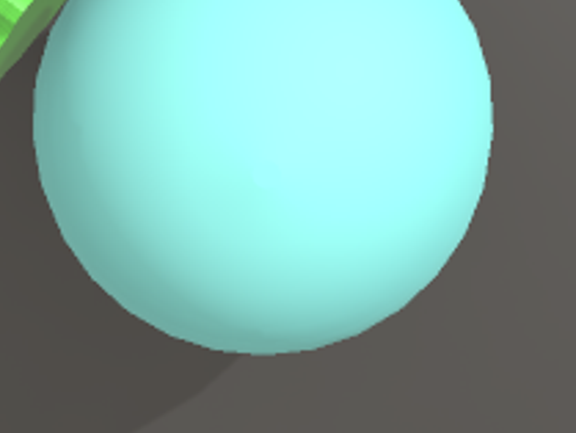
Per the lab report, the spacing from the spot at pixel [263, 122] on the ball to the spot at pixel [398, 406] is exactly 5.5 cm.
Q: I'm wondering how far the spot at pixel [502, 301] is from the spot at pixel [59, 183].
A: 5.4 cm
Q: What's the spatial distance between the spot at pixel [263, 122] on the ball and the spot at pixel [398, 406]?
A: 5.5 cm
